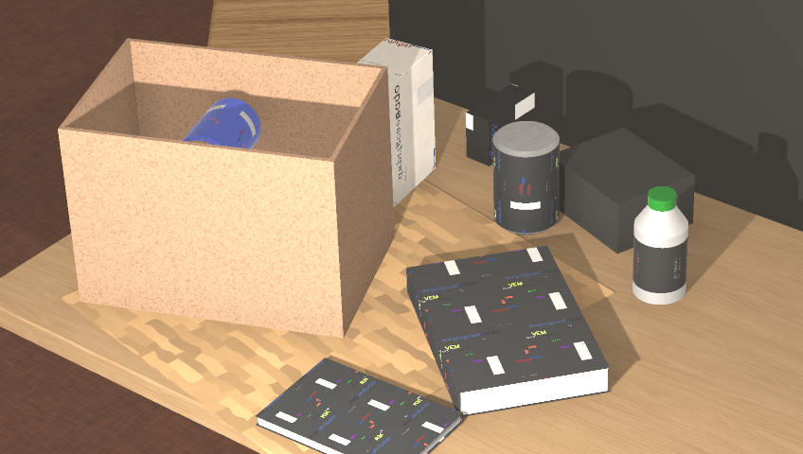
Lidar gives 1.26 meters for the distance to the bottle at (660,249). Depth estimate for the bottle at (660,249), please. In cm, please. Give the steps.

Depth ~ 126.0 cm (given)
So the depth is 126.0 cm.
